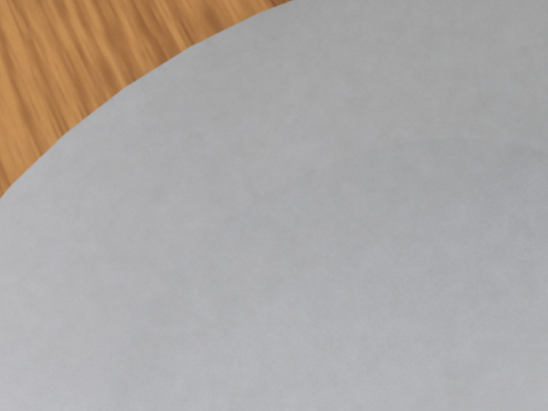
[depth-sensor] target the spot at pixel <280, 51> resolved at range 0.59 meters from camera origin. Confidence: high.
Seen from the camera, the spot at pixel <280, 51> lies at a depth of 0.59 meters.
